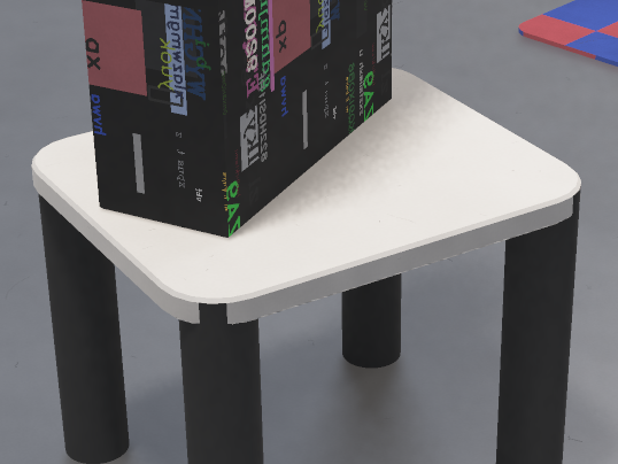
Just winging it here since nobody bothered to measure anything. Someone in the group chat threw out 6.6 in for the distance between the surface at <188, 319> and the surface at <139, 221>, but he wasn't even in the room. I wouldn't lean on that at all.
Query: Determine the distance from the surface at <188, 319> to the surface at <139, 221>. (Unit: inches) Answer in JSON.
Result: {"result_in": 1.7}
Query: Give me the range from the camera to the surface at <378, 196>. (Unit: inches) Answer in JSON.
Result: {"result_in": 18.8}
